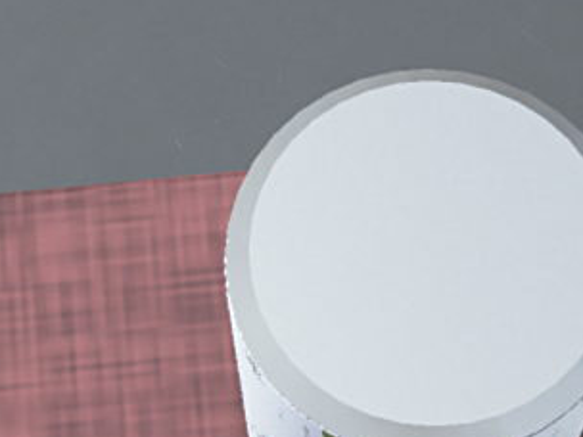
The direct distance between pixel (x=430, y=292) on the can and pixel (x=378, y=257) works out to 1 cm.
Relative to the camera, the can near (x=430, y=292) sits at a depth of 32.1 cm.
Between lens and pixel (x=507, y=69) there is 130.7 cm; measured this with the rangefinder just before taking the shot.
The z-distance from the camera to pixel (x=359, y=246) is 32.4 cm.
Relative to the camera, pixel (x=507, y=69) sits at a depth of 130.7 cm.
